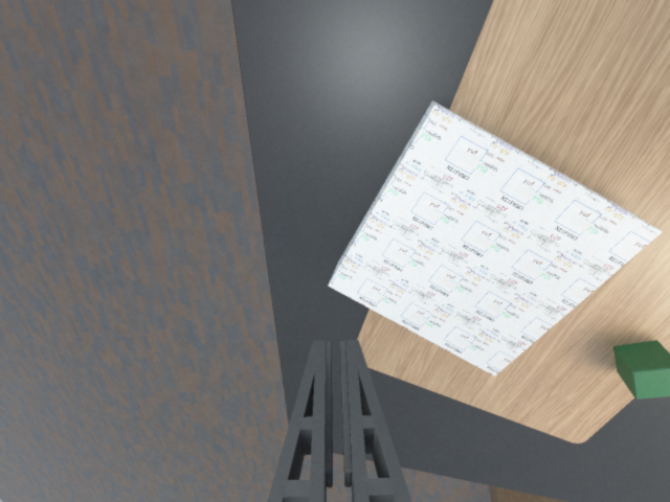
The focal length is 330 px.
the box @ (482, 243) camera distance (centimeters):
35
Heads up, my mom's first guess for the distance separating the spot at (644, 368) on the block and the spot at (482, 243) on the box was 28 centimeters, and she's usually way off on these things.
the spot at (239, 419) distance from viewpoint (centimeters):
215
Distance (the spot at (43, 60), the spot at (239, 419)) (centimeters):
210
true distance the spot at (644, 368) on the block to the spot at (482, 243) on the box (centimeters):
27
